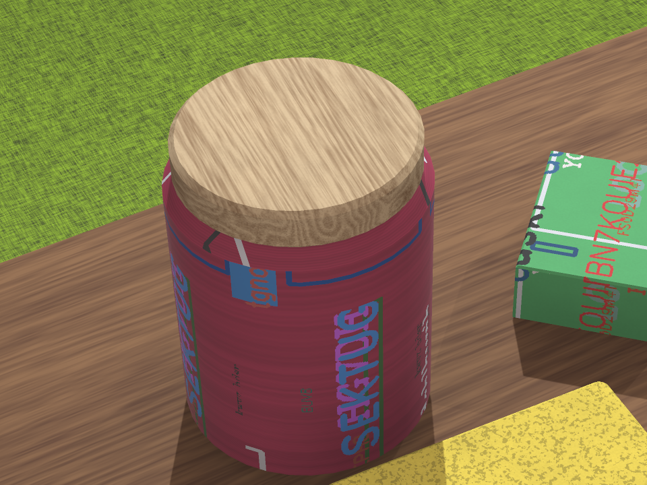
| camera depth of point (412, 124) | 0.55 m |
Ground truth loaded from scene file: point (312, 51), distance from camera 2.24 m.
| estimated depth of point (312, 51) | 2.24 m |
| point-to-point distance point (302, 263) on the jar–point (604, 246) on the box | 0.16 m |
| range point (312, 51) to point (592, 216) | 1.62 m |
